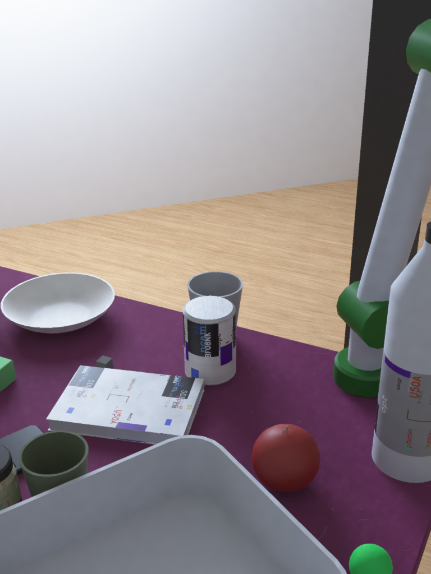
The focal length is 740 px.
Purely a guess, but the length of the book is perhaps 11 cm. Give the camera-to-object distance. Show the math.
Actual size ~ 18.4 cm
Edges: (59, 398), (195, 413)
Size in pixels = sqrt((195 - 59)**2 + (413 - 398)**2) = 137 px
Depth = focal length * actual size / size in pixels = 740 * 18.4 / 137 = 99.4 cm
